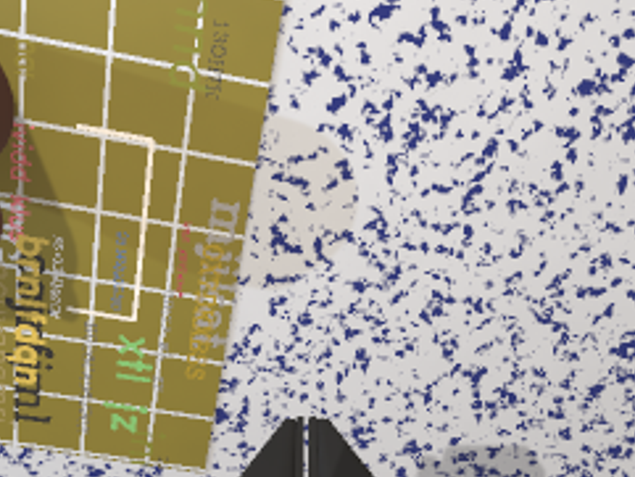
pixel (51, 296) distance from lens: 30.7 centimeters
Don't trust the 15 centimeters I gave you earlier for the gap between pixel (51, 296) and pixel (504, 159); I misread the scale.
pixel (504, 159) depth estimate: 28.6 centimeters
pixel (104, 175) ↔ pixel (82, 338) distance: 10.1 centimeters
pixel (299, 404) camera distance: 34 centimeters
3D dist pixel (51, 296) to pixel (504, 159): 25.9 centimeters
